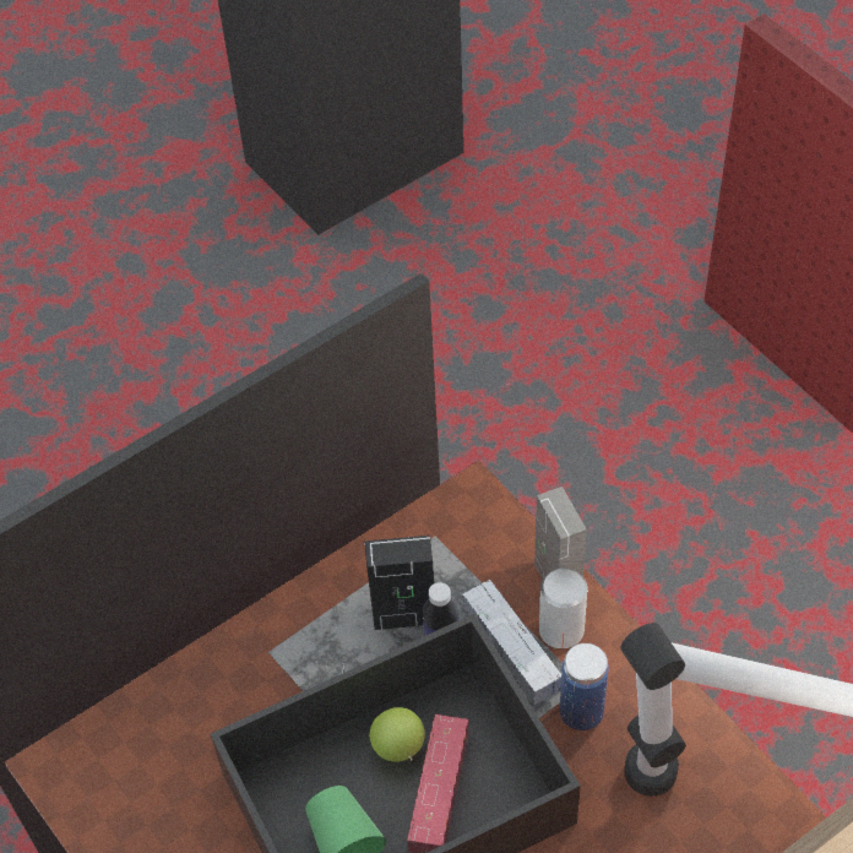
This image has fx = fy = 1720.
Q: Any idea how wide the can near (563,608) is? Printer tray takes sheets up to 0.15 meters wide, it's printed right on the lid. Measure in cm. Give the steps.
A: Depth ≈ 242.6 cm
Opposite edges: (539, 608), (585, 608)
Size in the image = 585 − 539 = 46 px
Real size = depth × size in the image / focal length = 242.6 × 46 / 1720 = 6.5 cm
